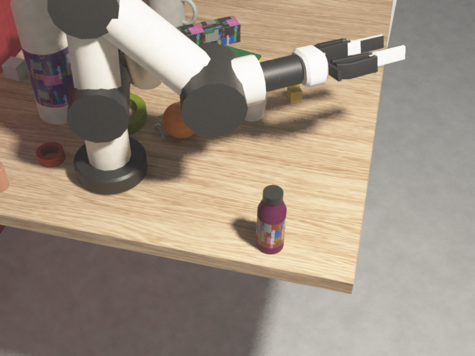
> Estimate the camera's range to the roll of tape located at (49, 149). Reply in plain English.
Estimated at 115.3cm.
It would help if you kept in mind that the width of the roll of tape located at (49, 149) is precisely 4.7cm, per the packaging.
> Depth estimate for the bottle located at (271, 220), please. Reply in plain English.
The camera is 94.3cm from the bottle located at (271, 220).
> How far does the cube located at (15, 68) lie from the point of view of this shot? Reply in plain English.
Depth: 129.5cm.
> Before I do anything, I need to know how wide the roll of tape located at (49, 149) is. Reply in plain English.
No need to estimate: it's 4.7cm.
